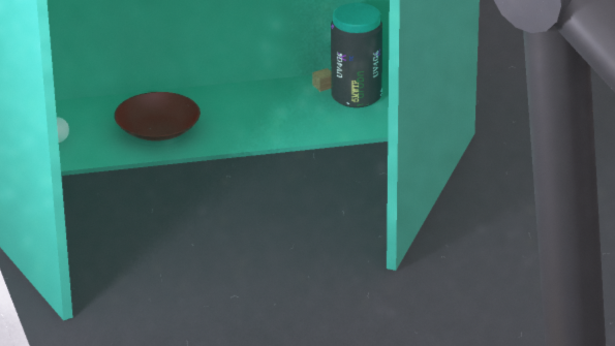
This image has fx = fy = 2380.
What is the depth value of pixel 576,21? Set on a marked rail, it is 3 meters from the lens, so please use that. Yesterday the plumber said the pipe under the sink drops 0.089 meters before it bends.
3 meters
